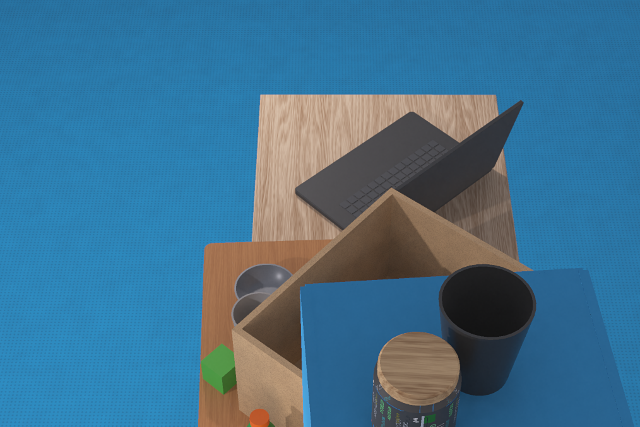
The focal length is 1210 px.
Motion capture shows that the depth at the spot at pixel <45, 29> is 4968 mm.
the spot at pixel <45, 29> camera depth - 4968 mm.
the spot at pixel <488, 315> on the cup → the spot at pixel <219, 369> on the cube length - 1102 mm.
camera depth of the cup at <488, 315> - 1412 mm.
